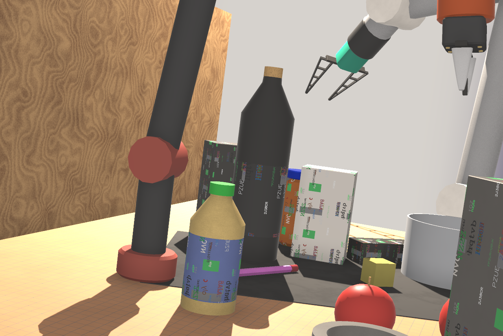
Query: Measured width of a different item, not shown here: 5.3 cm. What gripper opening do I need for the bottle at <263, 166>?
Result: 8.5 cm
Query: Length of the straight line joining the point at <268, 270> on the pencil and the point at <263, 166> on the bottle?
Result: 16.8 cm
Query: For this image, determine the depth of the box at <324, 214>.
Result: 121 cm
